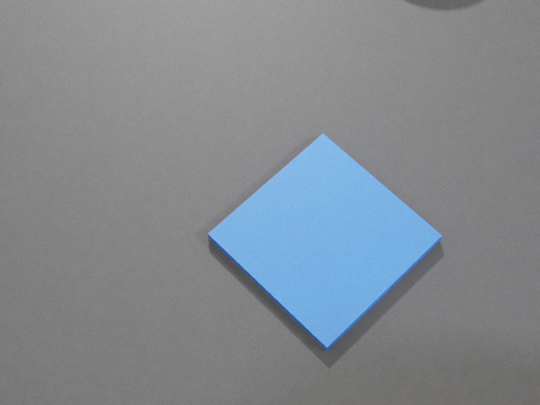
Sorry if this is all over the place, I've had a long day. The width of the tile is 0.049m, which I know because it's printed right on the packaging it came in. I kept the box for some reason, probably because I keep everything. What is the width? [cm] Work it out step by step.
Physical size = 4.9 cm (as stated)
No estimate is needed, so the answer is 4.9 cm.
